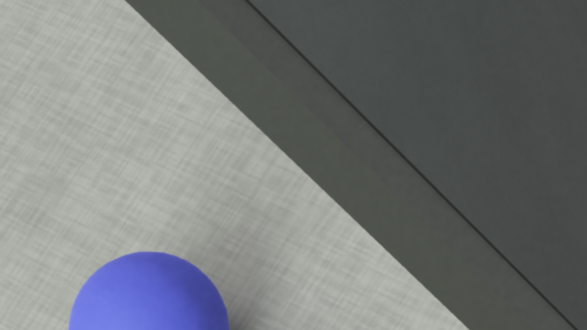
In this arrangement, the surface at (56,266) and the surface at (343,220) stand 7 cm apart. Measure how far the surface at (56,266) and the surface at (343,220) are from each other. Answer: 7 cm
